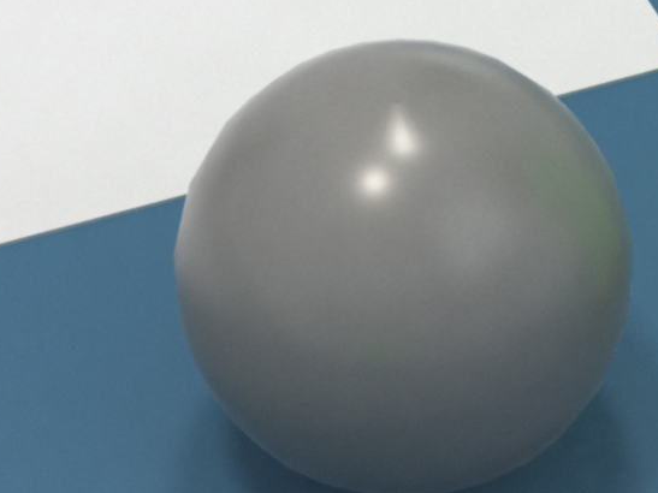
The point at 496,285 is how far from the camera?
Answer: Around 37.8 centimeters
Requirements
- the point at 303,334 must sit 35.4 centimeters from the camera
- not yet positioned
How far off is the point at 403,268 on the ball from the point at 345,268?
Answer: Around 0.7 centimeters
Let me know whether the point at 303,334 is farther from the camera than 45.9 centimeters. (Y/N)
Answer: N
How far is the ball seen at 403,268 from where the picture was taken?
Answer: Around 37.6 centimeters
